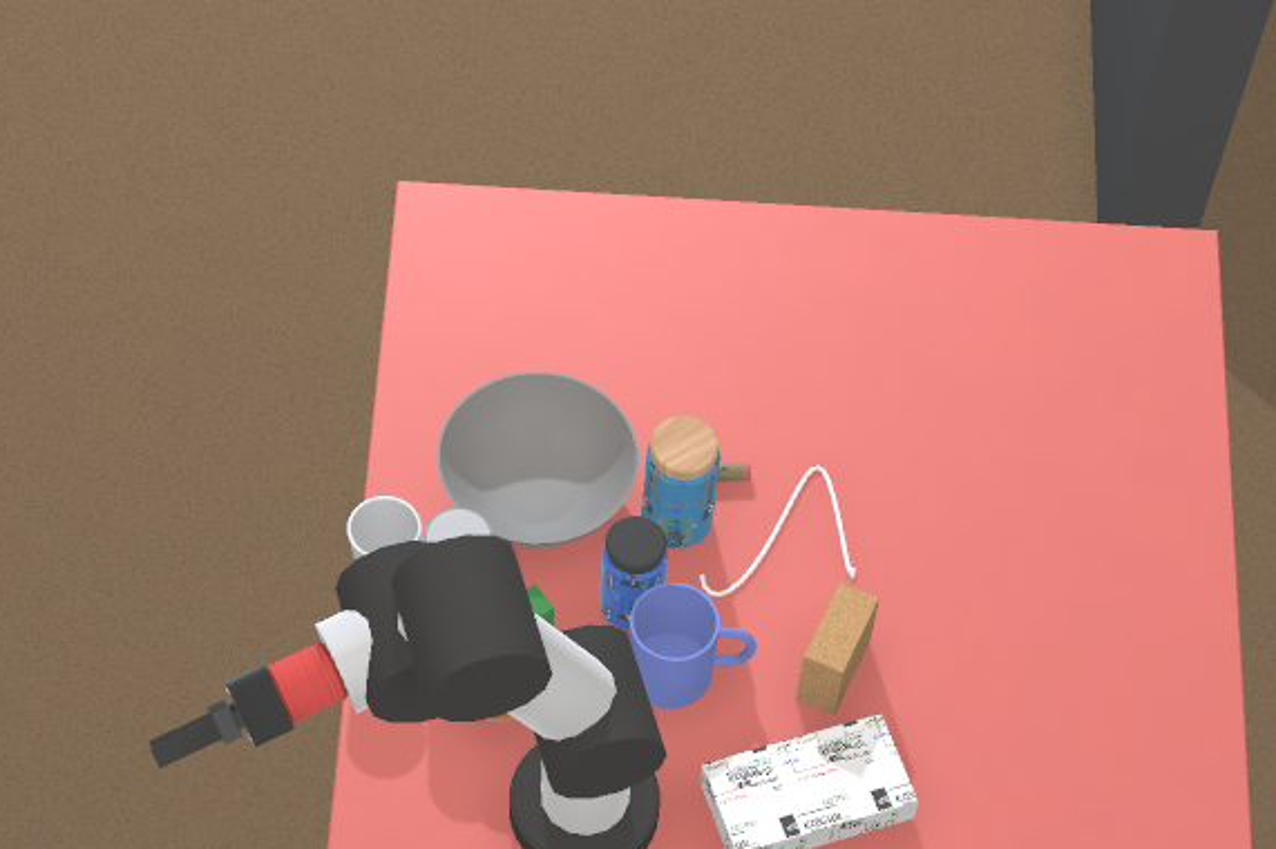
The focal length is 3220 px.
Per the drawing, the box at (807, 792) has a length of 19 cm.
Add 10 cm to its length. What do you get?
That would be 29 cm.
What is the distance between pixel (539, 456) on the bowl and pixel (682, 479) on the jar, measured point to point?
A string stretched from pixel (539, 456) on the bowl to pixel (682, 479) on the jar would measure 22 cm.
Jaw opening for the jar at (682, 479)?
The physical width of the jar at (682, 479) comes out to 7 cm.
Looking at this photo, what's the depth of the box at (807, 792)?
The depth of the box at (807, 792) is 304 cm.
